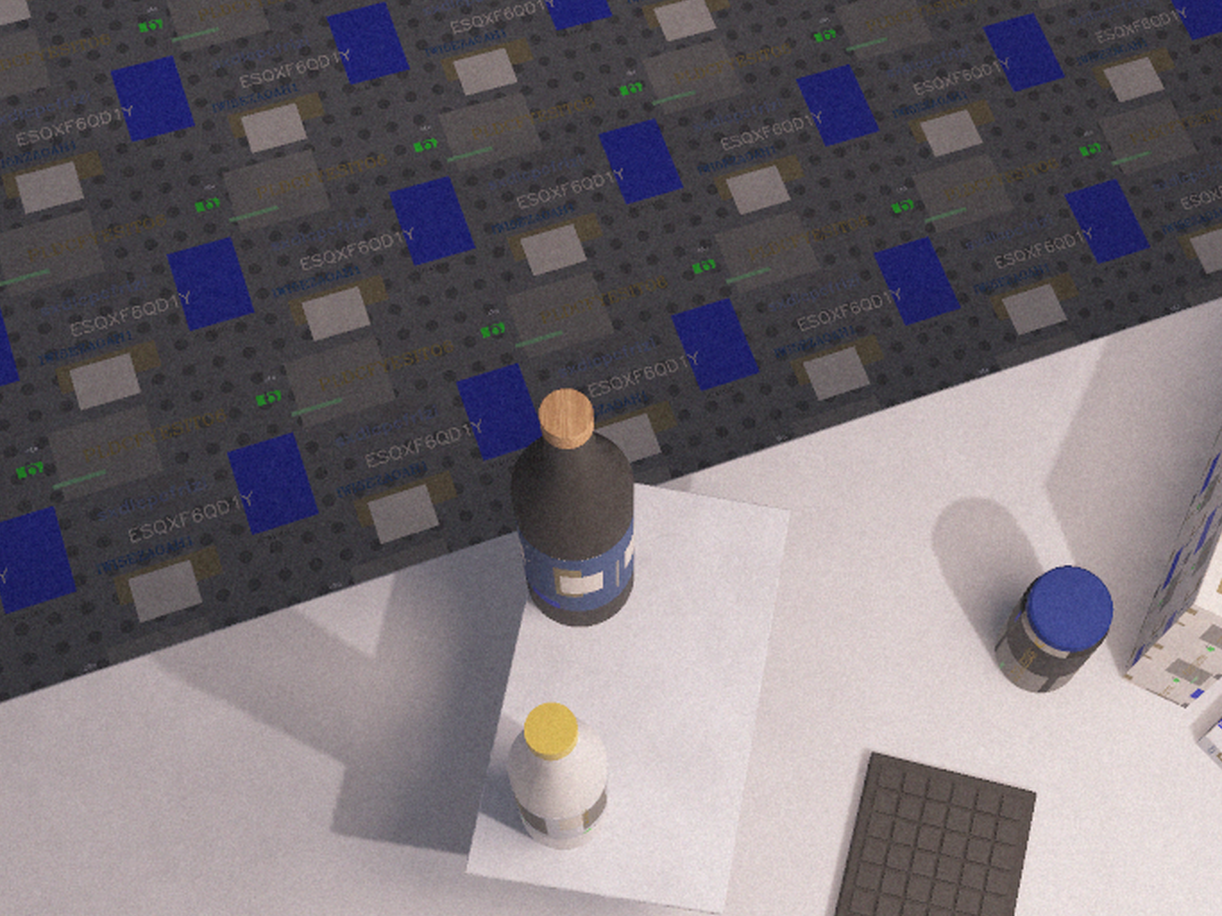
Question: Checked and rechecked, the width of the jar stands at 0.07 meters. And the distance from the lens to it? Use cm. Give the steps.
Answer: Actual span = 7.0 cm (given)
Endpoints: (1016, 604), (1091, 654)
Apparent span = √((1091 − 1016)² + (654 − 604)²) = 90 px
Focal length ≈ 1820 px
Distance = focal length × actual span ÷ apparent span = 1820 × 7.0 ÷ 90 = 141.6 cm
